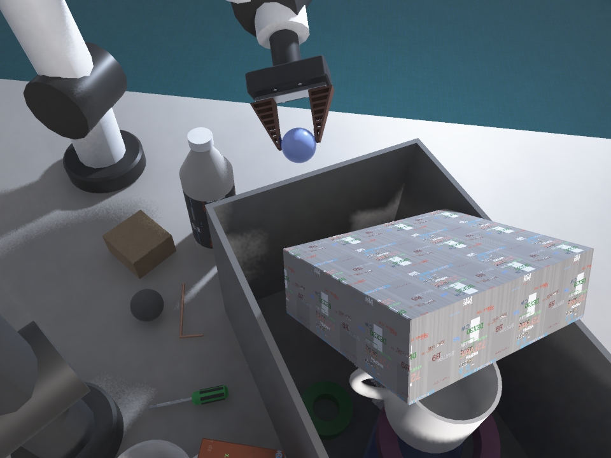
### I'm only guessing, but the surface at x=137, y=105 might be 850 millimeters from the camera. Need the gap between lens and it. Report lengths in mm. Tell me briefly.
Estimated at 930 millimeters.

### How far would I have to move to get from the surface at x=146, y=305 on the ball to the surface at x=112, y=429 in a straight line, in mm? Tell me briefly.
Roughly 152 millimeters in a straight line.

